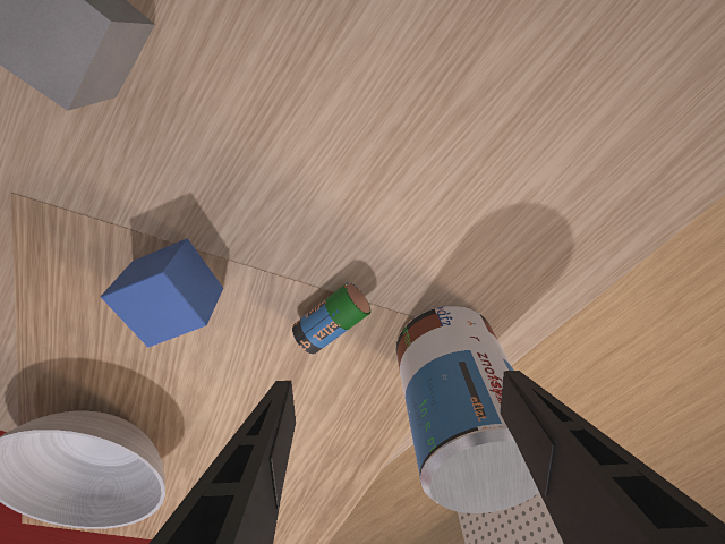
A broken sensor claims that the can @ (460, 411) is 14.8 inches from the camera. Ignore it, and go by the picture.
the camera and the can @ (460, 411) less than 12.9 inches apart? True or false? True.
